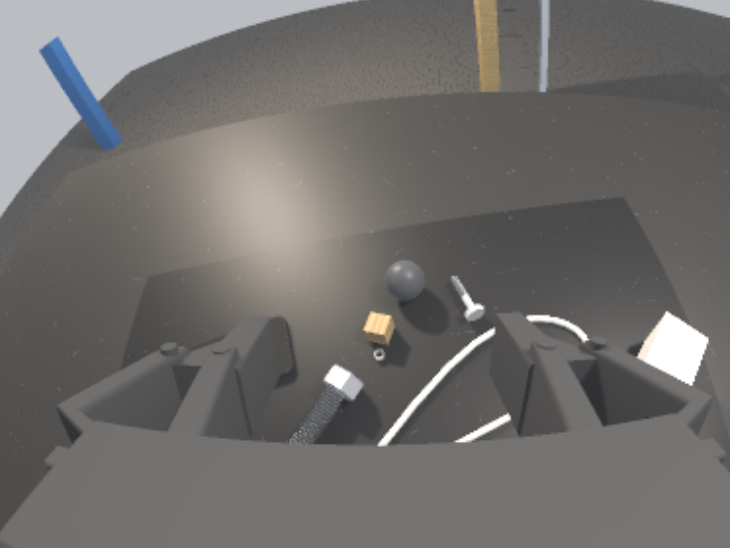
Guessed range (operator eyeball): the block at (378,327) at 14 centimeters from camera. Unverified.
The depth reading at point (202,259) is 51.6 centimeters.
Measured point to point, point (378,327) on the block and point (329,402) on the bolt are 8.3 centimeters apart.
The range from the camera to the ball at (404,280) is 37.3 centimeters.
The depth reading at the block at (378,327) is 36.5 centimeters.
